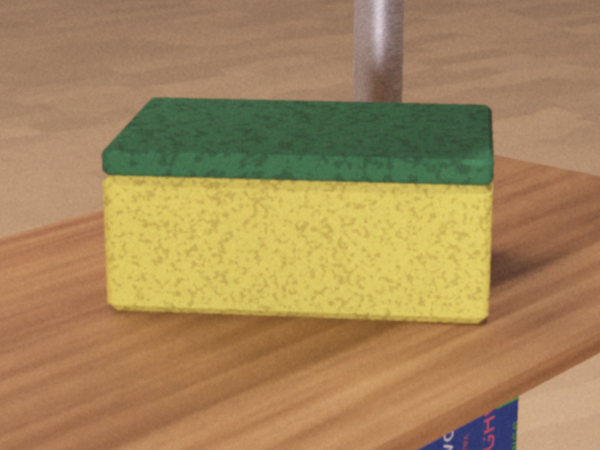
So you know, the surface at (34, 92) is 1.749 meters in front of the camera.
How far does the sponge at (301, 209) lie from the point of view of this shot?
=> 0.355 meters.
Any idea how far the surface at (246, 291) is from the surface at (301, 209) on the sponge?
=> 0.024 meters.
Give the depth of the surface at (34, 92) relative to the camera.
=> 1.749 meters.
